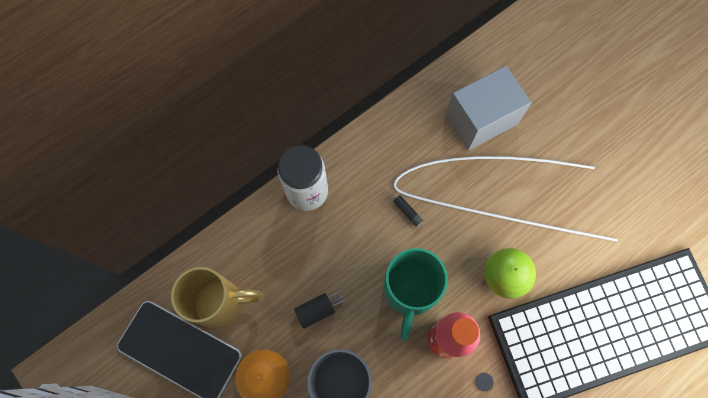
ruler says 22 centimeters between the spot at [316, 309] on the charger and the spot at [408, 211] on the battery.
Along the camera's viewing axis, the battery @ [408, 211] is 103 centimeters out.
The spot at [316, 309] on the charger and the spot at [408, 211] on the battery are 22 centimeters apart.
